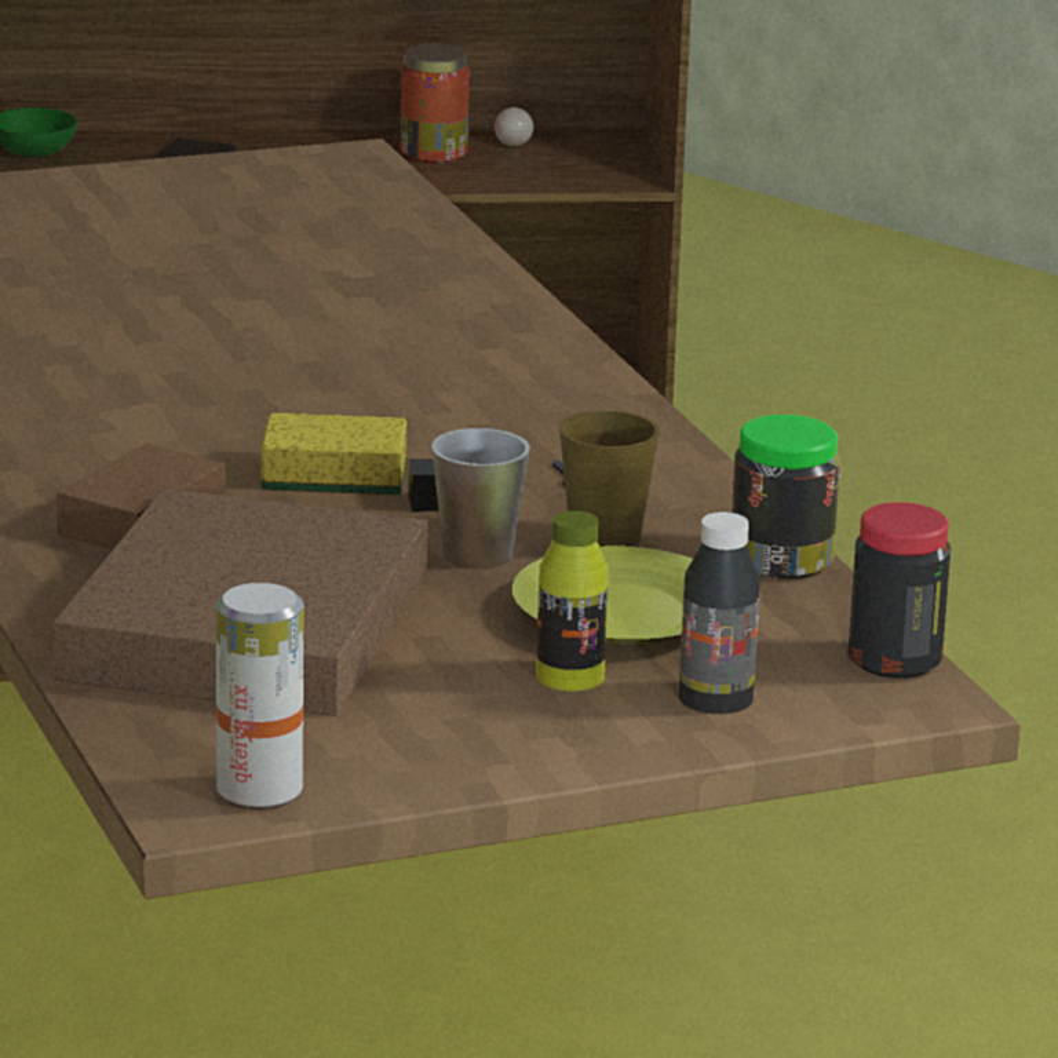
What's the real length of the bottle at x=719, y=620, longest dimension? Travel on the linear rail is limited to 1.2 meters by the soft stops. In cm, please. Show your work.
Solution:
Depth ≈ 266.3 cm
Edges: (714, 712), (725, 513)
Span in pixels = sqrt((725 - 714)^2 + (712 - 513)^2) = 199 px
Focal length ≈ 4070 px
True span = depth * span in pixels / focal length = 266.3 * 199 / 4070 = 13.0 cm
